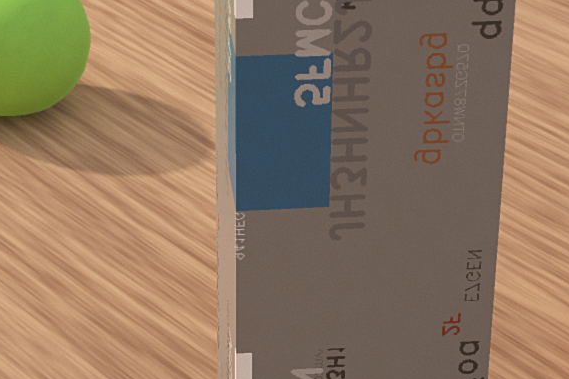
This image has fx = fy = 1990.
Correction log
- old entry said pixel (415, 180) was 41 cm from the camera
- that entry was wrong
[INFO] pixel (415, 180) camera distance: 52.3 cm.
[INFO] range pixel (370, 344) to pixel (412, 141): 6.4 cm.
